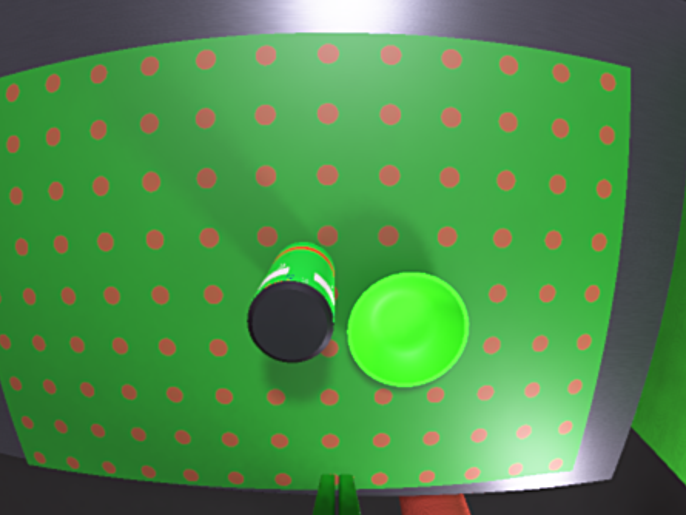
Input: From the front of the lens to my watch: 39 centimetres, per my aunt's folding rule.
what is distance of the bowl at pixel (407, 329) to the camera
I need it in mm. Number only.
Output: 410
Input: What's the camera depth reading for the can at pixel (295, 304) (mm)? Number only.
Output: 267
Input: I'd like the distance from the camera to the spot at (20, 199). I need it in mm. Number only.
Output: 379
